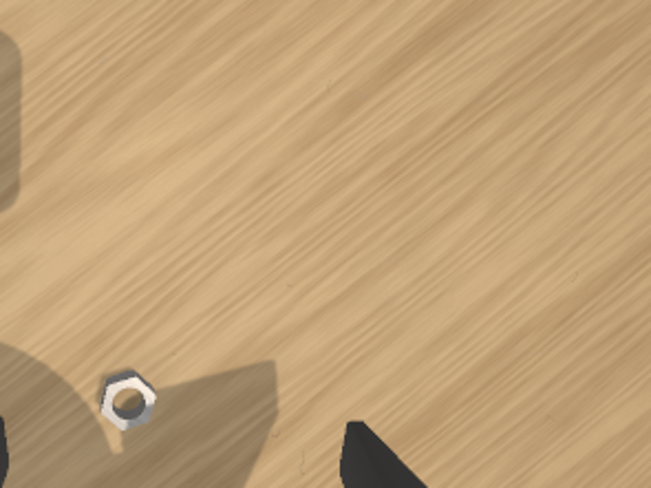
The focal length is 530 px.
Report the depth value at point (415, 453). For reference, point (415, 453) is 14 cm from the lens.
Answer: 14 cm
